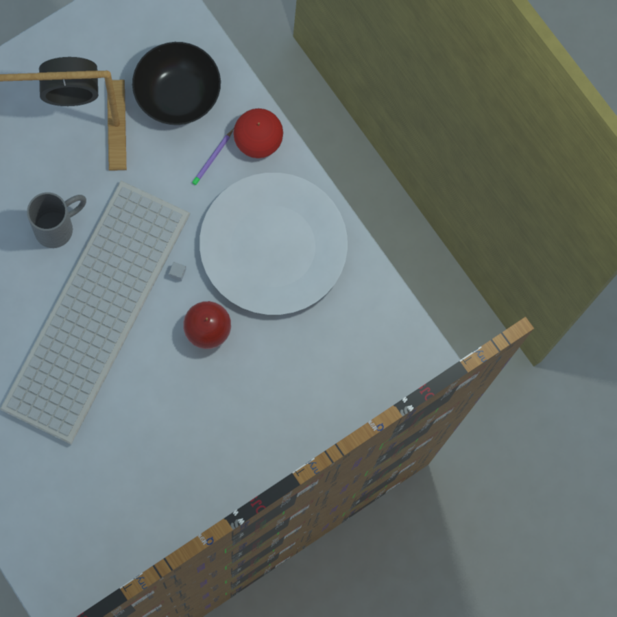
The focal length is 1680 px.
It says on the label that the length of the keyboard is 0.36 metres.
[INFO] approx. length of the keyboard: 0.36 metres
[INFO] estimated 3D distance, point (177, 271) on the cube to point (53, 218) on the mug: 0.19 metres
